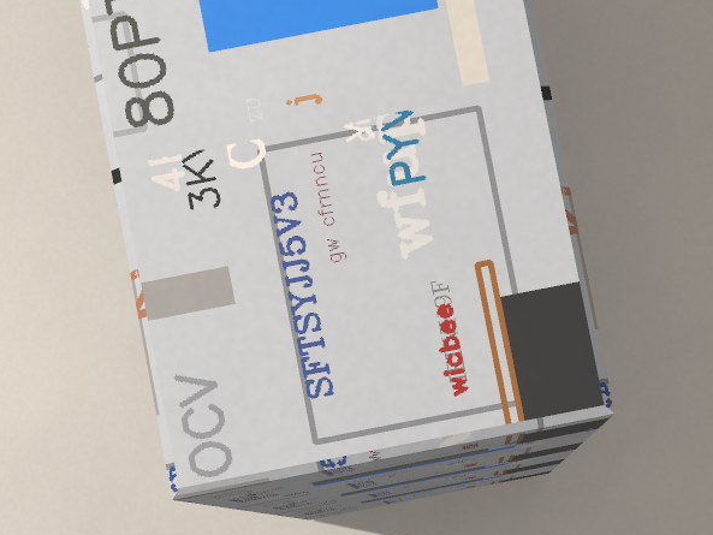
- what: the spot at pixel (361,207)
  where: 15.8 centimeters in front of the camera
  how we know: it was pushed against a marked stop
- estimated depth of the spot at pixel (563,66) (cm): 29.5
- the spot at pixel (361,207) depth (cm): 15.8
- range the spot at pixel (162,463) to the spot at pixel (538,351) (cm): 14.1
